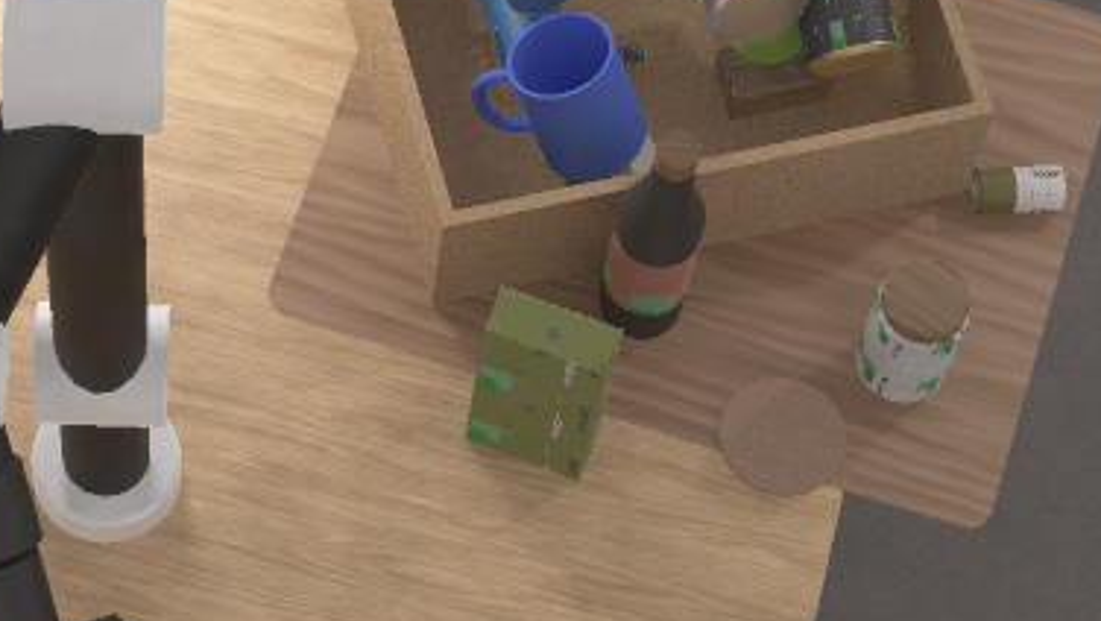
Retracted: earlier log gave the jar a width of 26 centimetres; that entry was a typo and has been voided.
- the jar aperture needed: 6 centimetres
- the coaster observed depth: 265 centimetres
